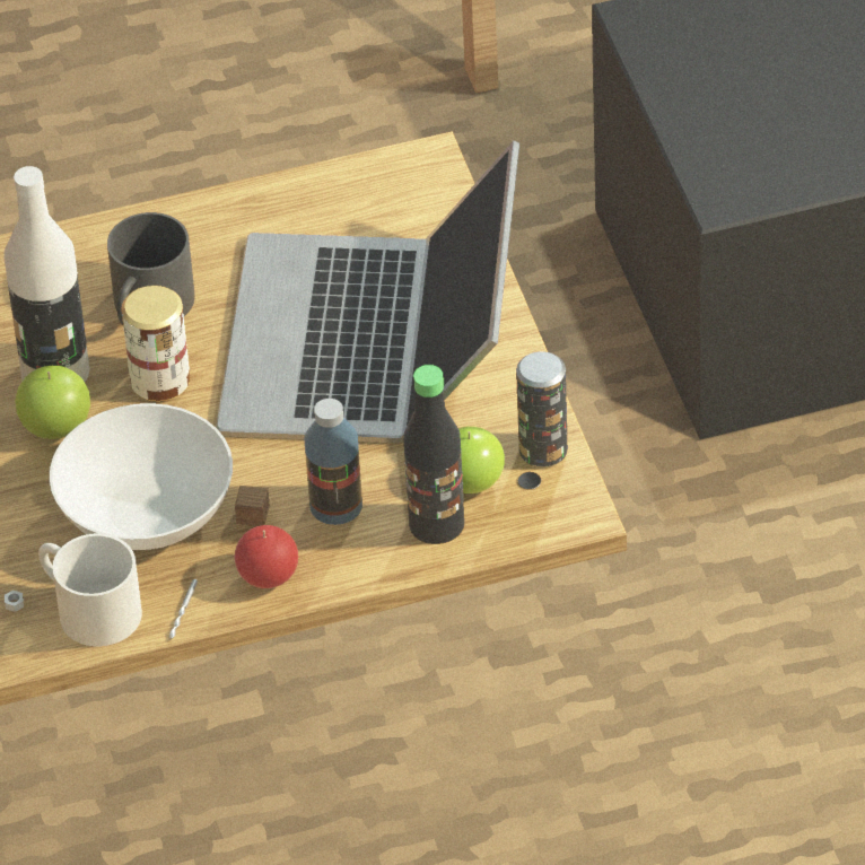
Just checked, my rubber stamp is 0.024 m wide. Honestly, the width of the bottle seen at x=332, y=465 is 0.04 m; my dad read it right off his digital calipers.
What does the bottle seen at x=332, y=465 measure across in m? 0.04 m.
